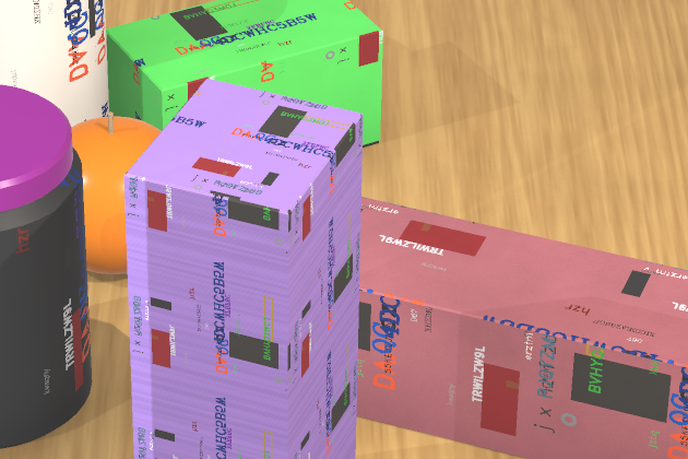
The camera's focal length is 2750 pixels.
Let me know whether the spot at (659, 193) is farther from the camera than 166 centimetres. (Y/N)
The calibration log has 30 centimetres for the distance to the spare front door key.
N
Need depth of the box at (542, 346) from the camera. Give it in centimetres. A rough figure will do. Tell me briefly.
The distance from the camera to the box at (542, 346) is 115 centimetres.
